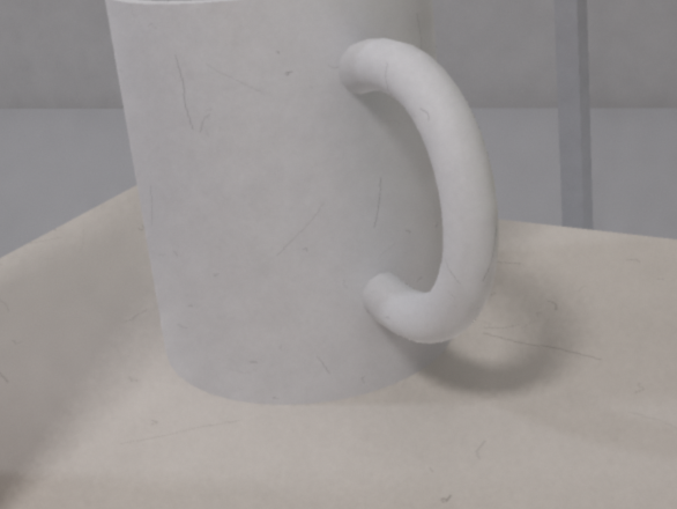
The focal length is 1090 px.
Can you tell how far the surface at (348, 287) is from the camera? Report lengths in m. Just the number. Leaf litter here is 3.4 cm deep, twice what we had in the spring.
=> 0.229
